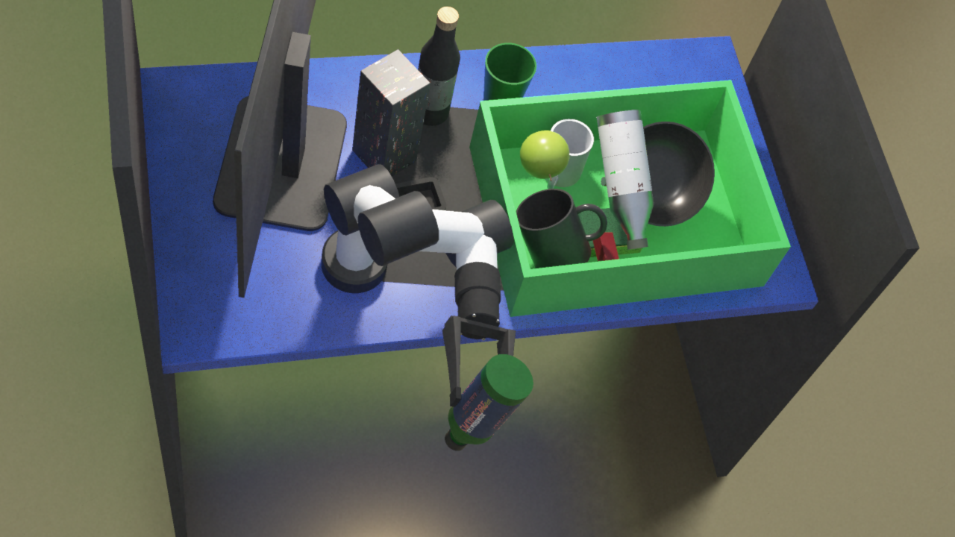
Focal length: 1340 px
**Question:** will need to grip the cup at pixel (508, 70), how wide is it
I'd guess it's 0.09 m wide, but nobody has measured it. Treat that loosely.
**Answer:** 0.08 m

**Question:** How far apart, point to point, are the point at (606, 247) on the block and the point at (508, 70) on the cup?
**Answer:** 0.35 m

